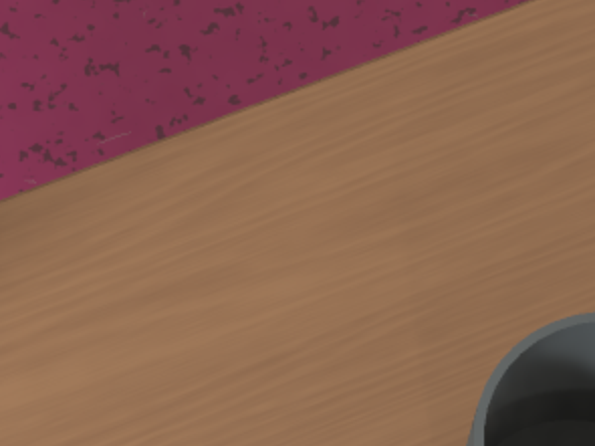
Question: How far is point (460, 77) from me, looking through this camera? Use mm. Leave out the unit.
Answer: 1001

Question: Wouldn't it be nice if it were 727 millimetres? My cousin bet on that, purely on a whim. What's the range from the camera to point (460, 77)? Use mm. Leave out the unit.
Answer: 1001

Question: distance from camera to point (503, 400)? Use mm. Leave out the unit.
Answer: 896

